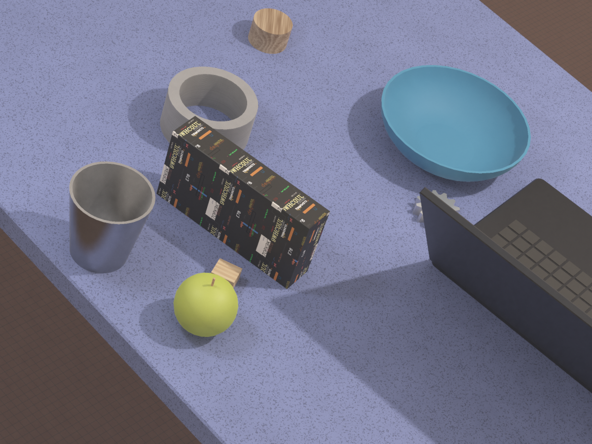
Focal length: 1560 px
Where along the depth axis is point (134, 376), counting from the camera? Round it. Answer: about 2.3 metres
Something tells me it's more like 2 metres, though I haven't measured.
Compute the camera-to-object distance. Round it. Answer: about 2.3 metres
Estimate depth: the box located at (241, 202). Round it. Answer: about 1.6 metres
